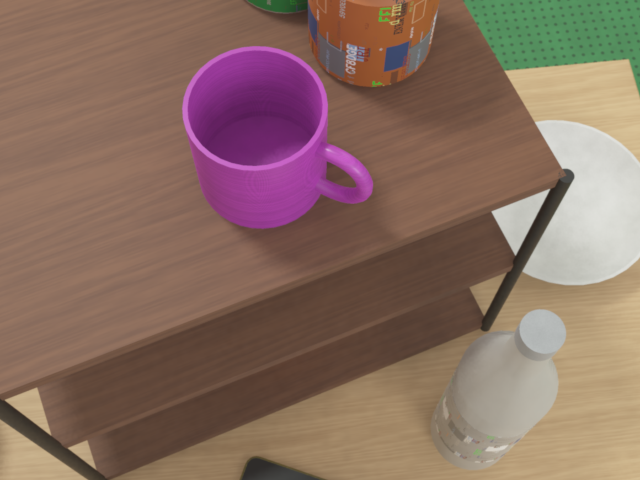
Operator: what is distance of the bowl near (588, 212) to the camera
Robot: Relative to the camera, the bowl near (588, 212) sits at a depth of 94.7cm.
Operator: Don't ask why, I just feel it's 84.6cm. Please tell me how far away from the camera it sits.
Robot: The distance between the lens and the bowl near (588, 212) is 94.7cm.
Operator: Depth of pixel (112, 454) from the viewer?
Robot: Measured from the camera, pixel (112, 454) is 83.6cm away.
